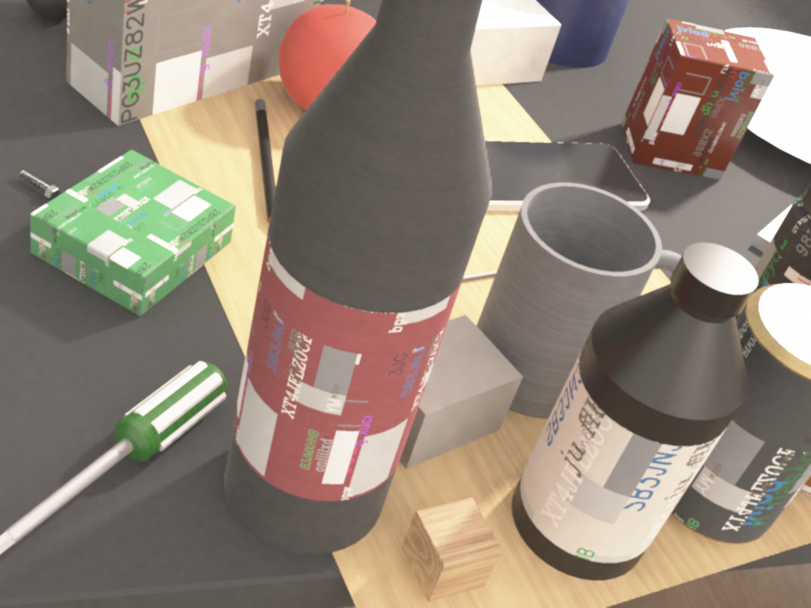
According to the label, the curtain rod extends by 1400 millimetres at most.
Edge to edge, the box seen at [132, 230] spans 82 millimetres.
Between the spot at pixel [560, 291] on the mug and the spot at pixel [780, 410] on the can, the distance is 112 millimetres.
